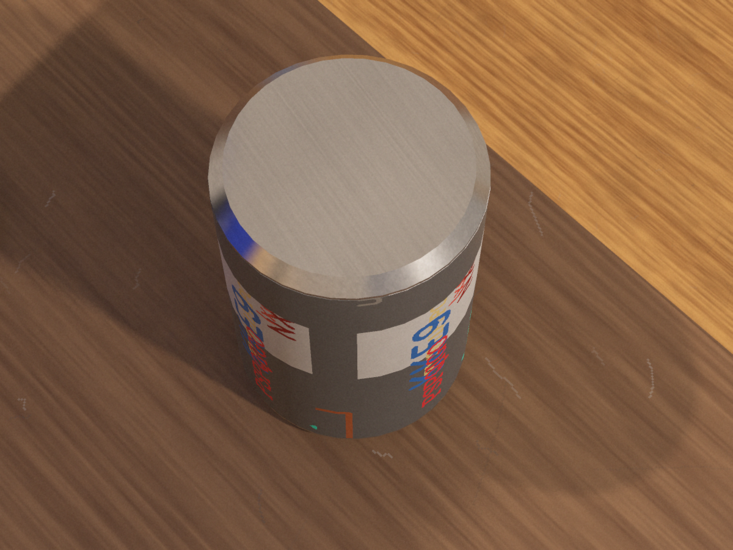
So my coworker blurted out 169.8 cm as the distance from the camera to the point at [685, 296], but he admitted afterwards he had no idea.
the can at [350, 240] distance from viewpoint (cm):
36.5
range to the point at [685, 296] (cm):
135.9
